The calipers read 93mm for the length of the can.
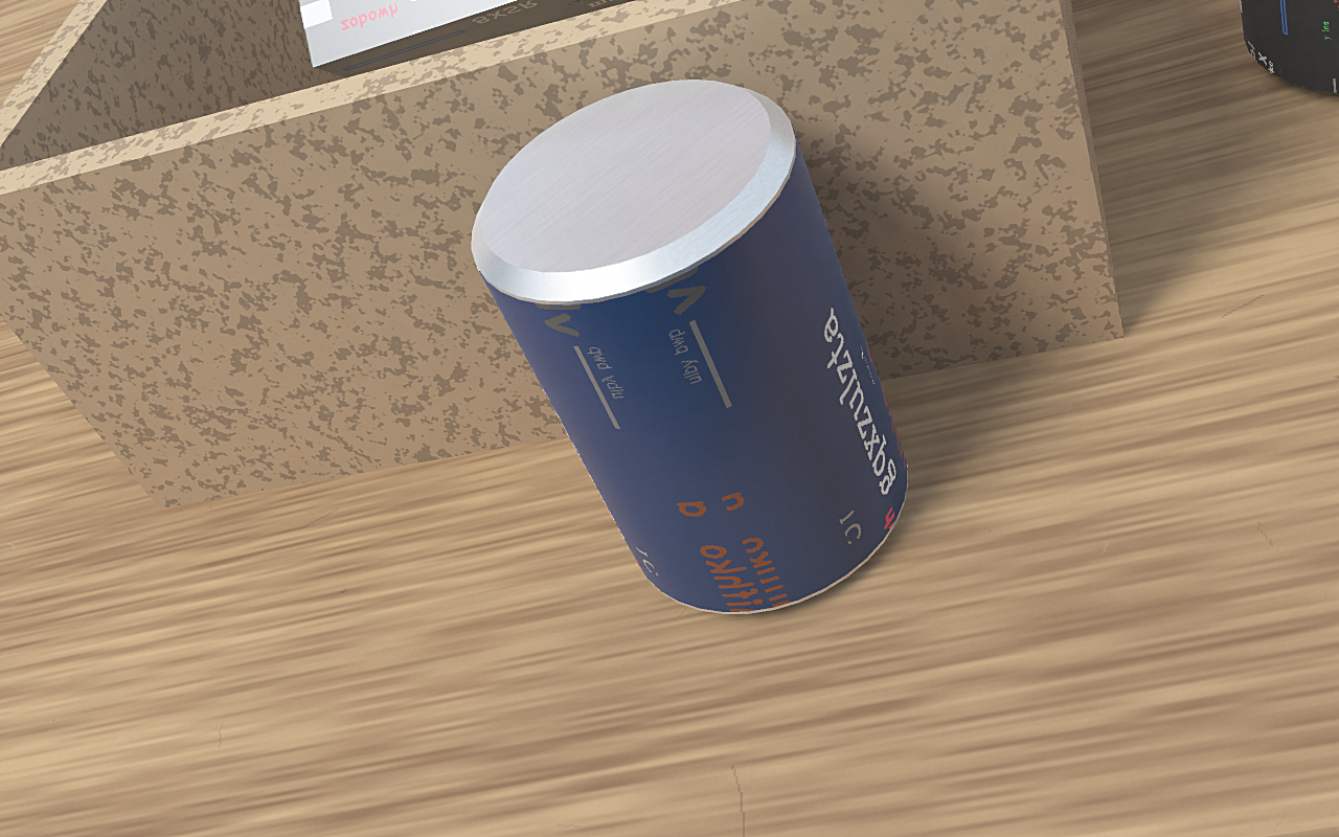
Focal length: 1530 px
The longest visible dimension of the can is 93mm.
